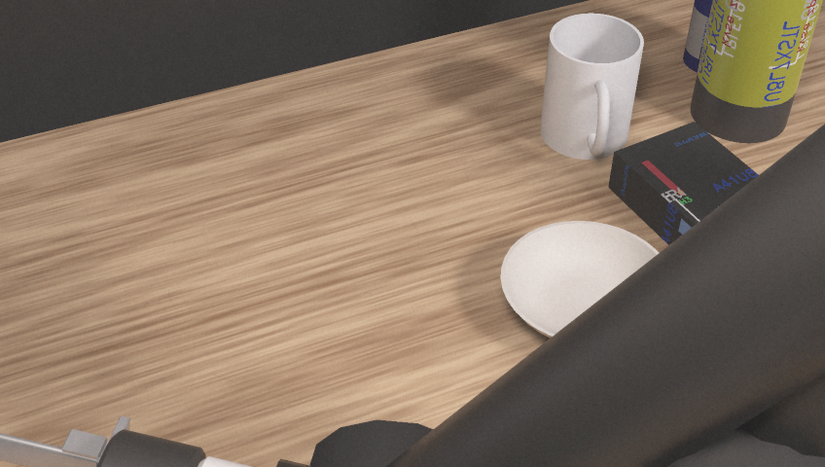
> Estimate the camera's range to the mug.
0.935 m
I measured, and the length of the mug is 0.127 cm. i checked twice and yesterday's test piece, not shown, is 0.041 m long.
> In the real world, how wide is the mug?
0.077 m
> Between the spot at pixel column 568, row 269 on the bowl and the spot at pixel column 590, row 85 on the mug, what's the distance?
0.164 m
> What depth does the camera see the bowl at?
0.882 m
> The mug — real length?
I think there's been a mix-up: it looks like 0.127 m, not 0.127 cm.
